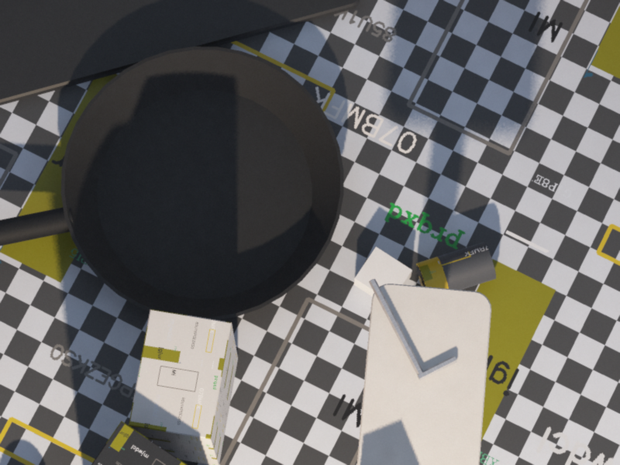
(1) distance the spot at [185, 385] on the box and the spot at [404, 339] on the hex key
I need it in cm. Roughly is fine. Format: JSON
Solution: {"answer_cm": 19}
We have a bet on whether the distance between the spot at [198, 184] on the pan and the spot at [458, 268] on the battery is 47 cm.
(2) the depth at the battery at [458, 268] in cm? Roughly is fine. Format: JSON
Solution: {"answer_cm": 199}
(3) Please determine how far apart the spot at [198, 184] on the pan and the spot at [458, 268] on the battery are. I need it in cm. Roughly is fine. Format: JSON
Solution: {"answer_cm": 24}
